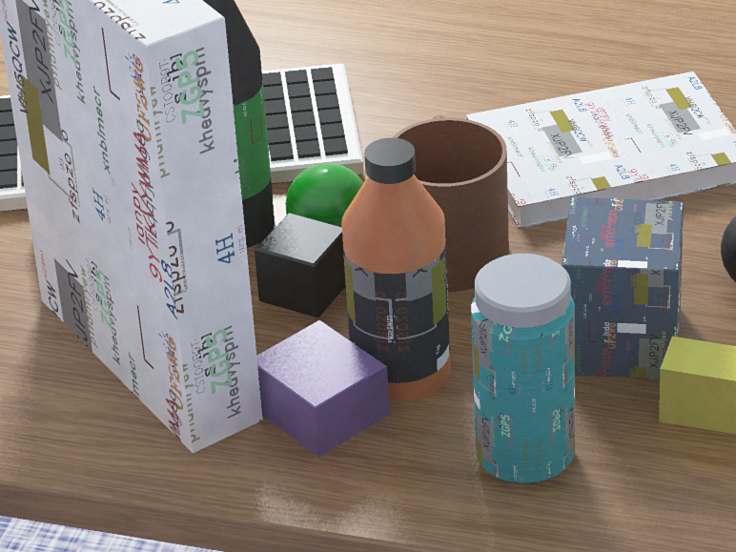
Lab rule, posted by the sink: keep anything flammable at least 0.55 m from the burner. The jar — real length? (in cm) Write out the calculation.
Distance ≈ 147.8 cm
Endpoints: (522, 254), (522, 482)
Apparent size = 482 − 254 = 228 px
Focal length ≈ 2510 px
Physical size = distance × apparent size / focal length = 147.8 × 228 / 2510 = 13.4 cm
